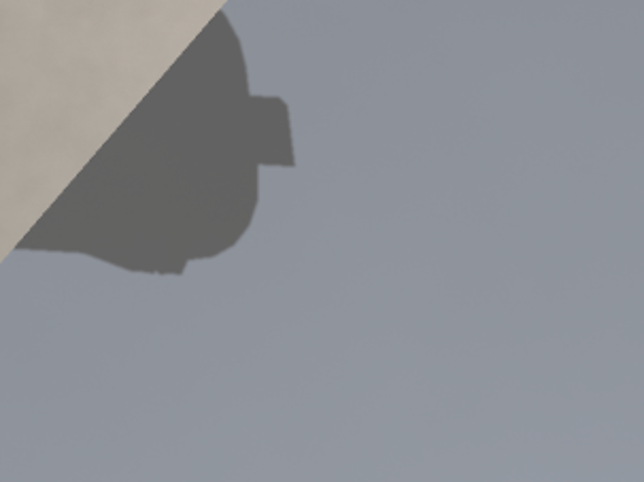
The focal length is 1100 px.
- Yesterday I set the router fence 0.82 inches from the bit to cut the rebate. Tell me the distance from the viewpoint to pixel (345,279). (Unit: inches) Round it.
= 9
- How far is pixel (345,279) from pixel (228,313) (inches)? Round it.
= 1
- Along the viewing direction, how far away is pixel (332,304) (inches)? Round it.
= 9
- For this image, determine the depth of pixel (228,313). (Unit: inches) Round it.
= 9
